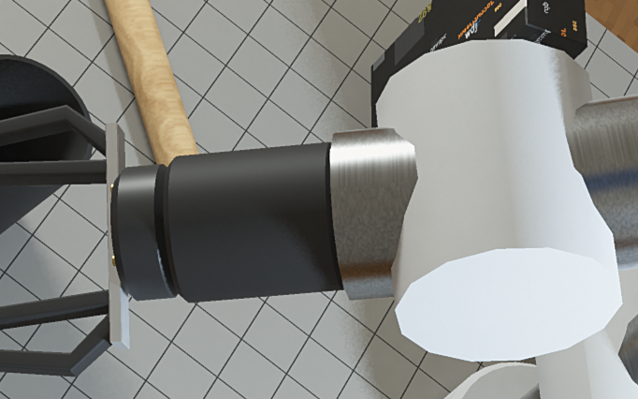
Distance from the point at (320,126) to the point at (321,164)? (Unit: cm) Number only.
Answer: 38.4
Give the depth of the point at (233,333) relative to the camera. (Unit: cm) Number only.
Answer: 144.2
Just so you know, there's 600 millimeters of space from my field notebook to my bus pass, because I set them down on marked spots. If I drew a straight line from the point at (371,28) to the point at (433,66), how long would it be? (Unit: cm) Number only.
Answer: 44.8
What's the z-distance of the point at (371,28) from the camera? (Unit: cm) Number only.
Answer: 161.6
